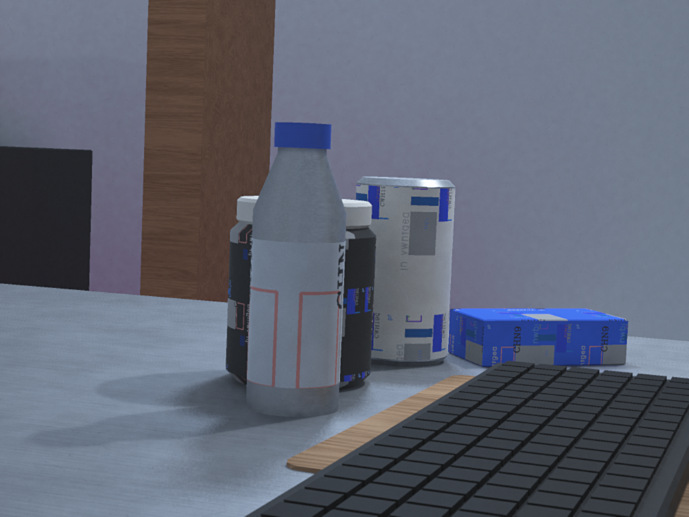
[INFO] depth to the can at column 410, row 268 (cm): 81.3
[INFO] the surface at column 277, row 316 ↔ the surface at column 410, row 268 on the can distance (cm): 18.3
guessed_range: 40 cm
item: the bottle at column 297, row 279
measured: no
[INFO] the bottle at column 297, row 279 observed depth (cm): 64.6
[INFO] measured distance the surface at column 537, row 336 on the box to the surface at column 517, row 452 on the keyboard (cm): 32.6
